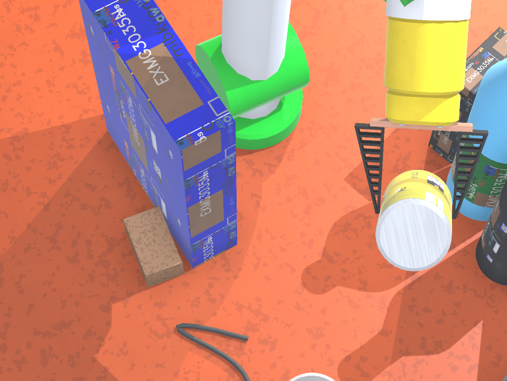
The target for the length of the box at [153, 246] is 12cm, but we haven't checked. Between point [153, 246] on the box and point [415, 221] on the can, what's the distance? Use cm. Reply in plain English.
I get 43.8cm.
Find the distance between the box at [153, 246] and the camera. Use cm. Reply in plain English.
Approximately 139.4cm.
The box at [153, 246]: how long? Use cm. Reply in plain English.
Looks like 8.4cm.
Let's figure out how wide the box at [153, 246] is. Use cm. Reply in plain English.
The box at [153, 246]: about 4.8cm.
